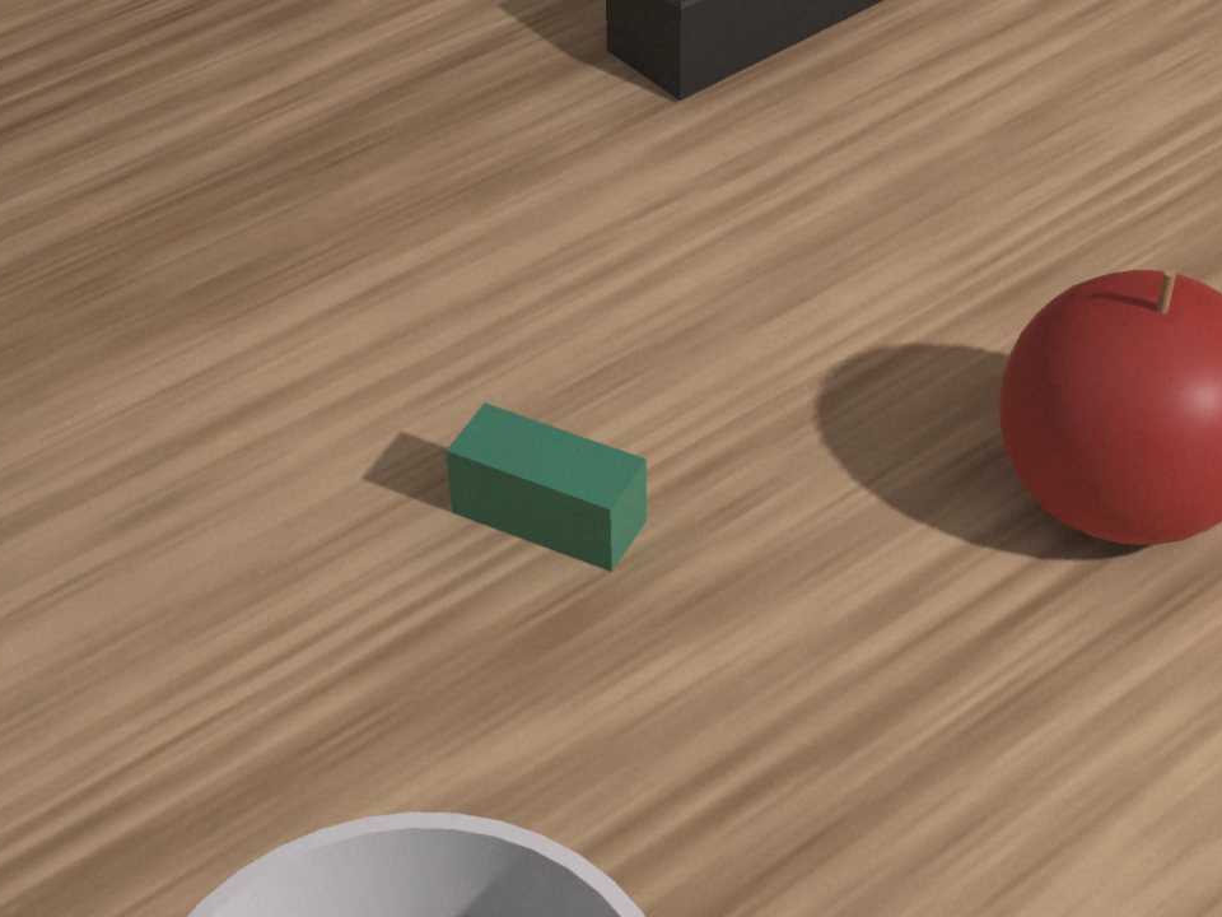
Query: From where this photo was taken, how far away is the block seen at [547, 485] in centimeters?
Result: 45.6 centimetres
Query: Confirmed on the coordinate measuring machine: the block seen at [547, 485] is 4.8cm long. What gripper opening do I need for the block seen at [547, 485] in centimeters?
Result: 2.6 centimetres
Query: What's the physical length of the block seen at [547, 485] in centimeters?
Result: 4.8 centimetres
